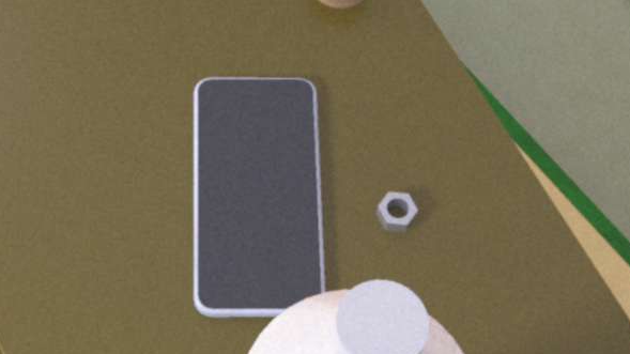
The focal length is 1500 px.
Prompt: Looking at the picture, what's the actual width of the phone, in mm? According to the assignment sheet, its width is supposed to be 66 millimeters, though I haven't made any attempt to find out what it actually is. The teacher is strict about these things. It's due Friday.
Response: 70

